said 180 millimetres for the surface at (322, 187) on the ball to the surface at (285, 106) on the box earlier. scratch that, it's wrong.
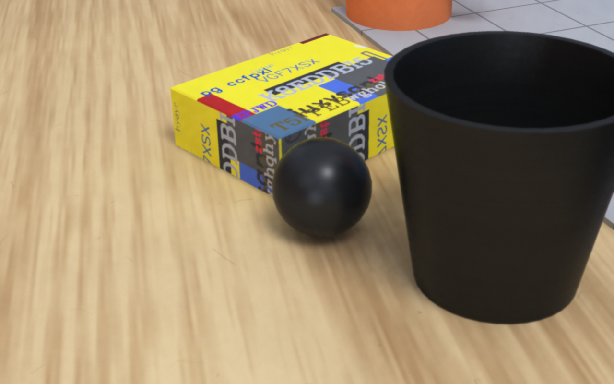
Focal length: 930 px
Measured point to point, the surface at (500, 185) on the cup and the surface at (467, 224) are 20 millimetres apart.
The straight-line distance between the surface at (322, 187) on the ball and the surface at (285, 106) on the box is 70 millimetres.
